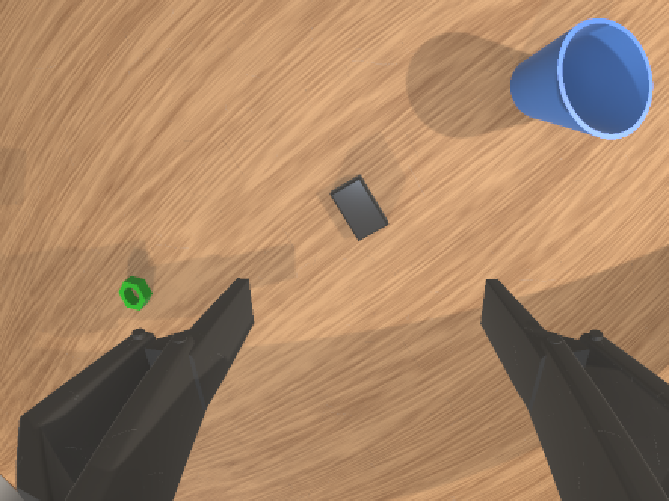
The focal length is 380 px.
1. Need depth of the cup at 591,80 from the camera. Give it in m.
0.194 m
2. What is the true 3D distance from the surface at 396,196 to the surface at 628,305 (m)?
0.254 m
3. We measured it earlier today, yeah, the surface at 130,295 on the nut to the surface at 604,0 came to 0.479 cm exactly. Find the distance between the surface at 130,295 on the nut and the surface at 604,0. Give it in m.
It looks closer to 0.479 m, so I'd double-check that 0.479 cm.
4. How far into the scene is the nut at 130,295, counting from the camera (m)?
0.315 m
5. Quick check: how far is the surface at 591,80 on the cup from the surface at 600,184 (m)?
0.096 m
